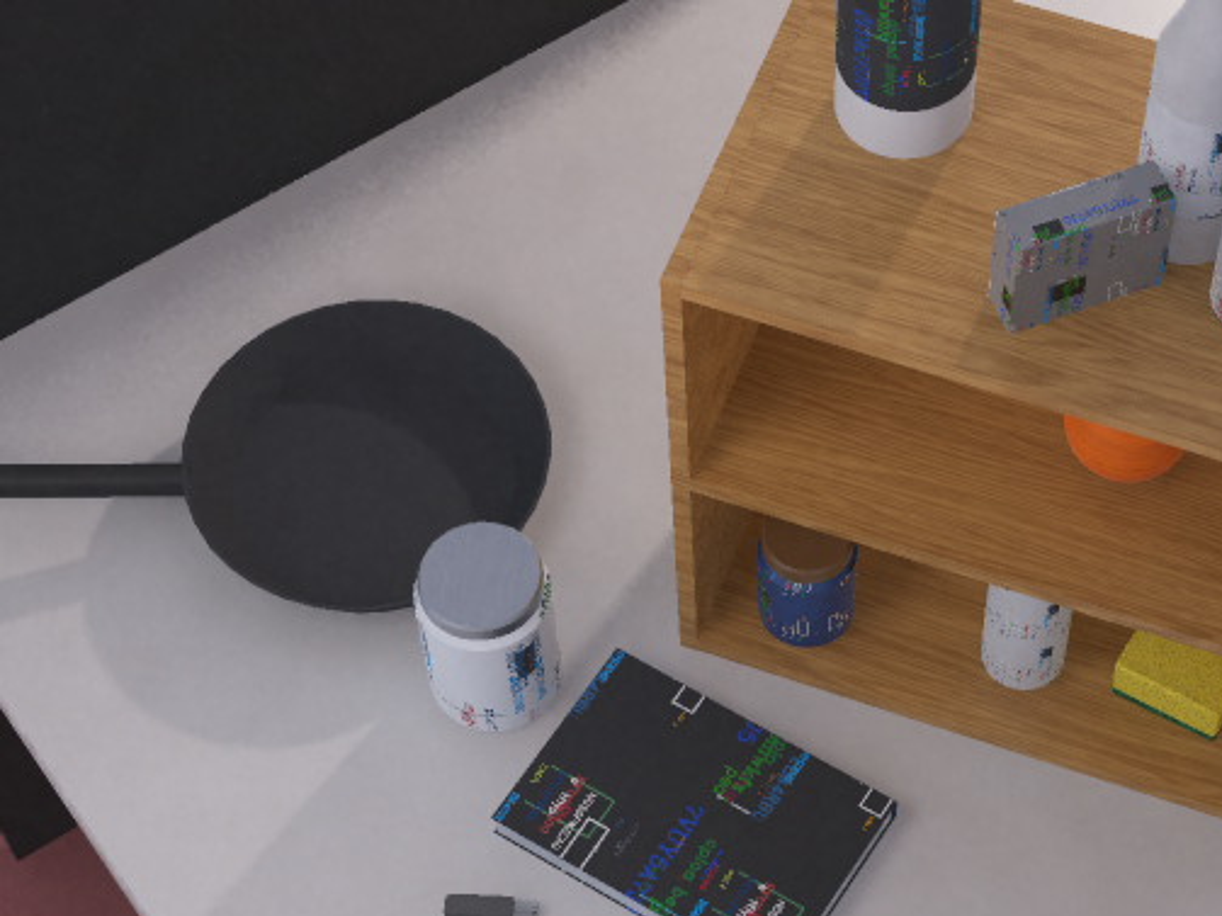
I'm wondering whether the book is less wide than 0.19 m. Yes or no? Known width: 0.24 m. No.
